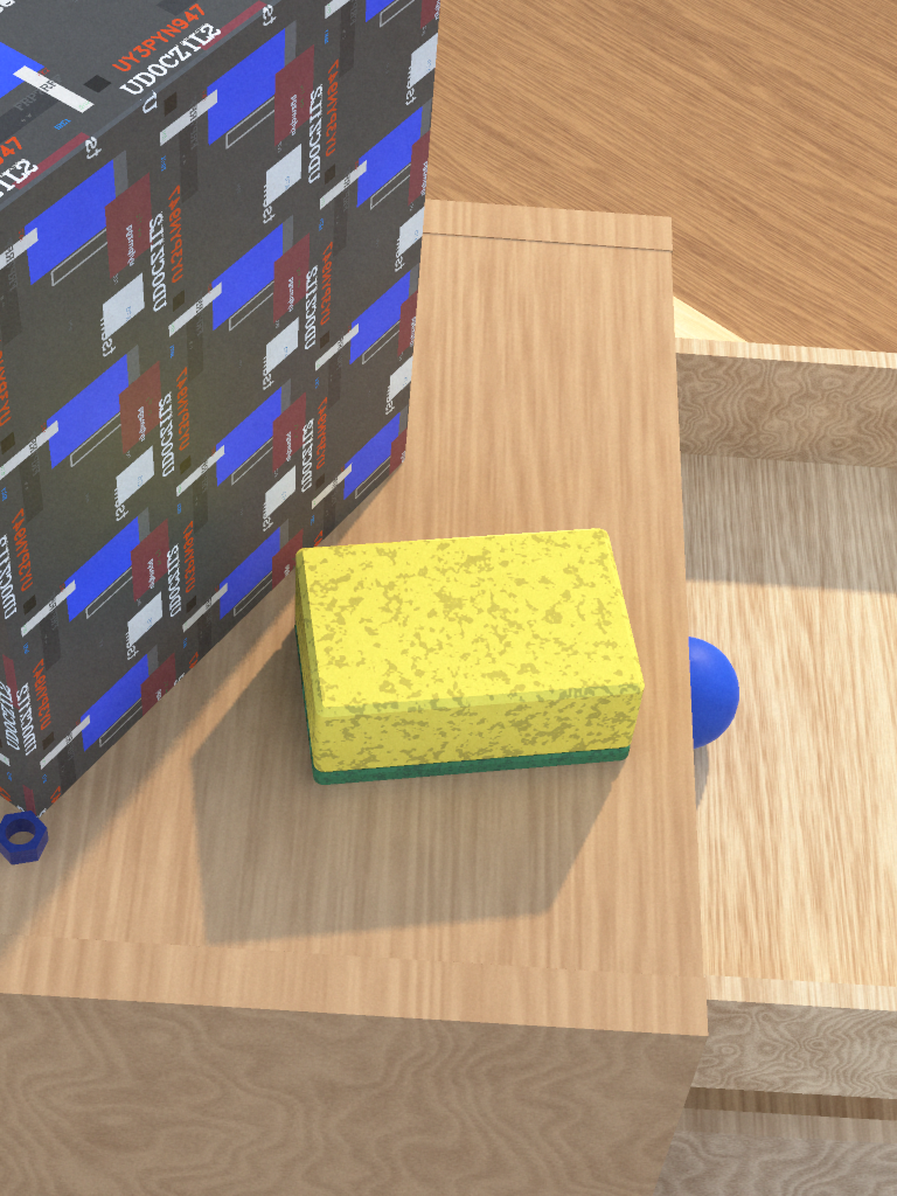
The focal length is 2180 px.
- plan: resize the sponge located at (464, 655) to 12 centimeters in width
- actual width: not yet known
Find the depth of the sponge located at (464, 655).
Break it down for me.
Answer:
Physical size ~ 7.0 cm
Edge pixels: (459, 537), (479, 771)
Size in the image = sqrt((479 - 459)**2 + (771 - 537)**2) = 235 px
Distance = focal length * physical size / size in the image = 2180 * 7.0 / 235 = 64.9 cm
